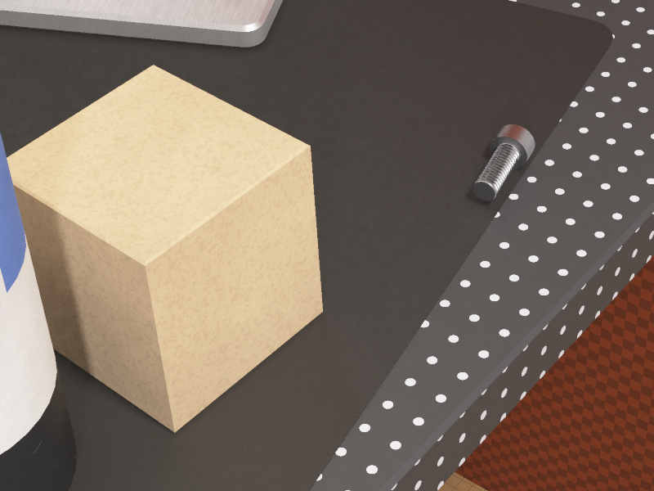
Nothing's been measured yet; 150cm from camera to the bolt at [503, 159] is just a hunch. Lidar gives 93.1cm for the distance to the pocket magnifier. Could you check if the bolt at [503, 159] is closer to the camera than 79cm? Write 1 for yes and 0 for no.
1
